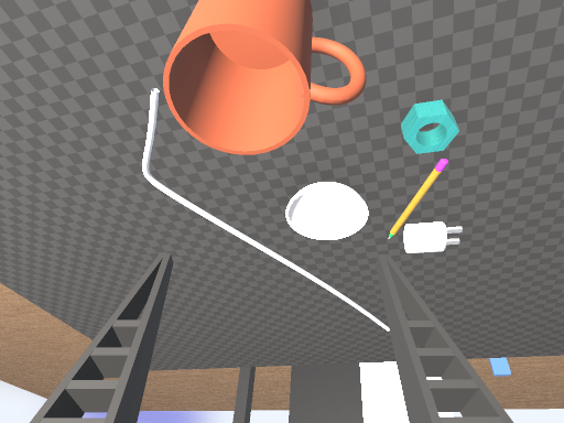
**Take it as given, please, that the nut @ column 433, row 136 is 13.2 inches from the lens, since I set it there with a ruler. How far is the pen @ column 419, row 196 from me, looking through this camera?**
about 15.6 inches

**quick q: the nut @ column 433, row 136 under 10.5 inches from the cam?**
no

